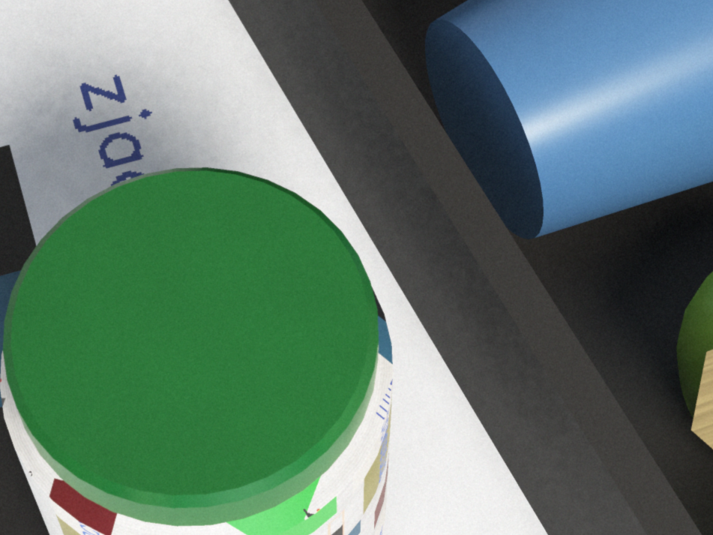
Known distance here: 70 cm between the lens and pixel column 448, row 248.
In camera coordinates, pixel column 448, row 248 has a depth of 70 cm.
